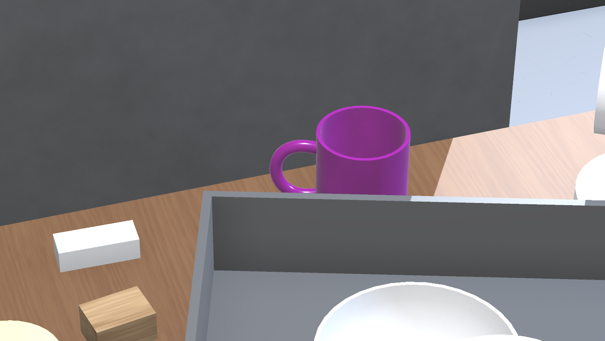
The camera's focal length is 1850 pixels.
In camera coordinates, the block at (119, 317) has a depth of 1.35m.
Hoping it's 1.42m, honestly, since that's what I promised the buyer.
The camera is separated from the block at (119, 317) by 1.35m.
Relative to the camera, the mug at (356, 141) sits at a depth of 1.49m.
